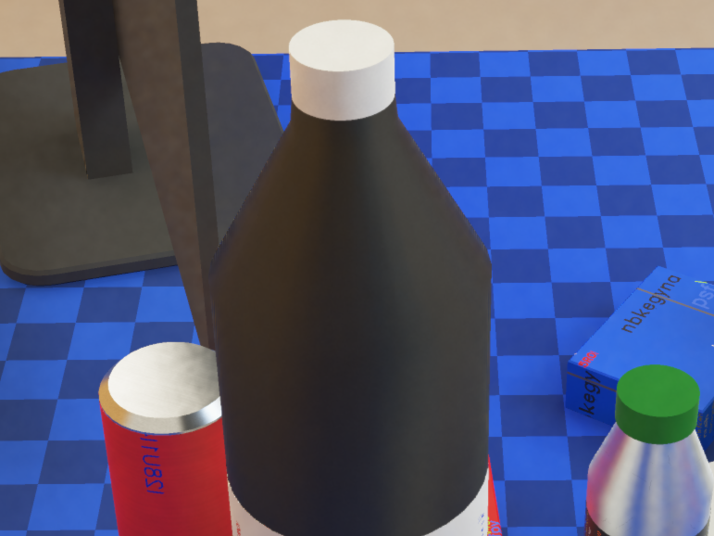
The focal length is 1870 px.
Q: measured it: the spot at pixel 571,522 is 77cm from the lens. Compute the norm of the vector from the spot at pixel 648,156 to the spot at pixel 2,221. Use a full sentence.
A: The vector from the spot at pixel 648,156 to the spot at pixel 2,221 has a length of 34cm.
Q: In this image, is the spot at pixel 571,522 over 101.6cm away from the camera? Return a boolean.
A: false
